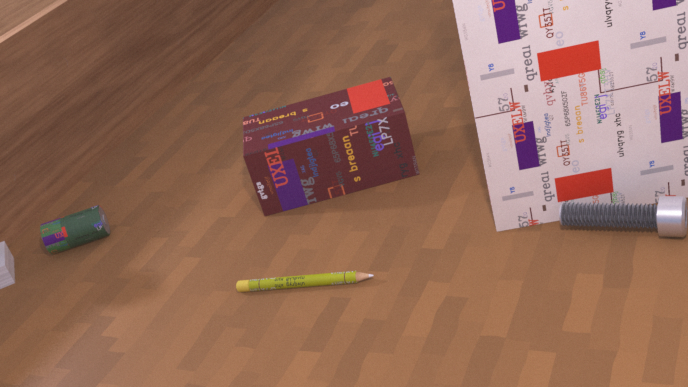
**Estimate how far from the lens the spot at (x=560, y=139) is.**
Estimated at 0.663 m.

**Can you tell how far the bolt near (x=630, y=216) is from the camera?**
About 0.653 m.

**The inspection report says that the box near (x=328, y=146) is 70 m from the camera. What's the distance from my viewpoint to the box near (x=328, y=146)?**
About 0.796 m, going by the photo. Is 70 m a typo?

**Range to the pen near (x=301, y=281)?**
The depth is 0.708 m.

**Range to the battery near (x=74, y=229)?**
The depth is 0.851 m.

